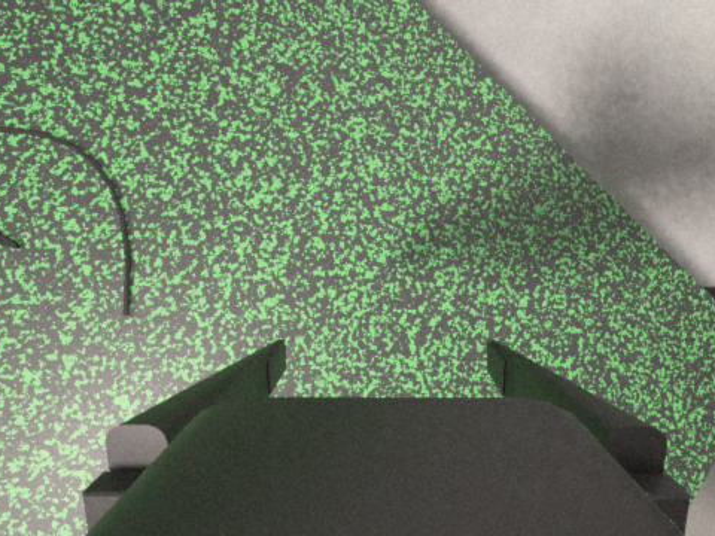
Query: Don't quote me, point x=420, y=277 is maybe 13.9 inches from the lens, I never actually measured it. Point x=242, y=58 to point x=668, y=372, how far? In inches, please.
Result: Approx. 15.7 inches.
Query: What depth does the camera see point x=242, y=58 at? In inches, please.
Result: Approx. 10.3 inches.
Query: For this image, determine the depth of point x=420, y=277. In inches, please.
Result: Approx. 10.3 inches.
